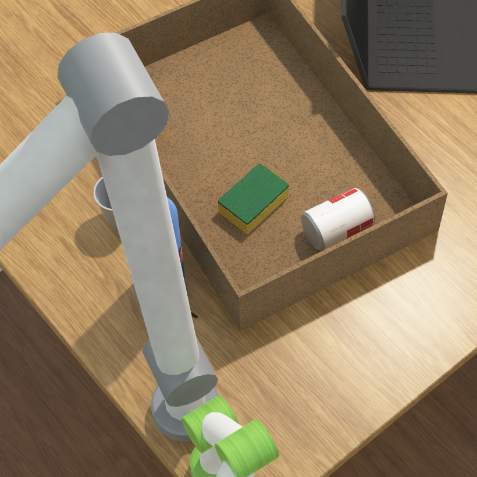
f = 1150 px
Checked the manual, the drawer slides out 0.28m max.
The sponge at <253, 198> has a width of 0.08m.
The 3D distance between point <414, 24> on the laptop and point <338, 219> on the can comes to 0.52m.
